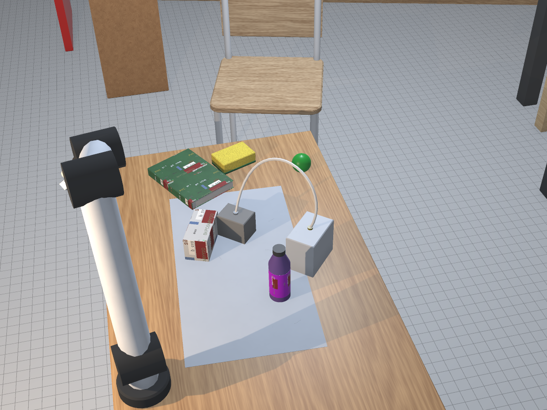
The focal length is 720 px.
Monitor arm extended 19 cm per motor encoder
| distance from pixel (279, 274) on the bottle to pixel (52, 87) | 262 cm |
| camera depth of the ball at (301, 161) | 208 cm |
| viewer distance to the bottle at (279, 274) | 167 cm |
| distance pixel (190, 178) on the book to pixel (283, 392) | 76 cm |
